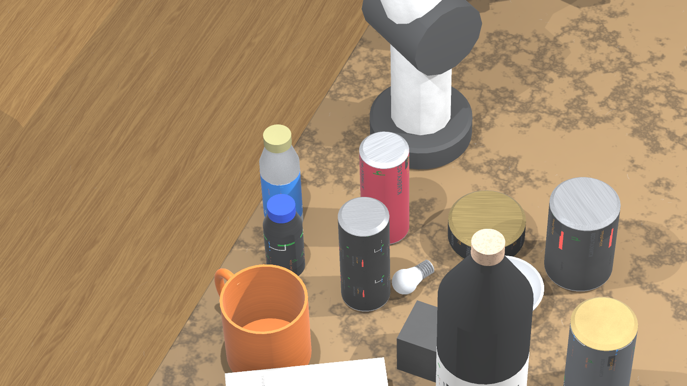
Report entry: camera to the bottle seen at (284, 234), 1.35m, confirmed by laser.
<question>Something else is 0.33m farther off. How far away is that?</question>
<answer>1.68m</answer>
